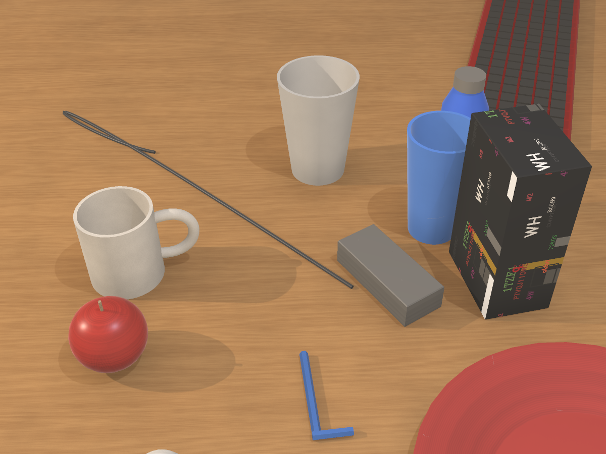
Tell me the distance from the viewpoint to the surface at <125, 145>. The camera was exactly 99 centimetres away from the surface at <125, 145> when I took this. From what you told me, 99 centimetres.
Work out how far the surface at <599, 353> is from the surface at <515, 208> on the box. 16 centimetres
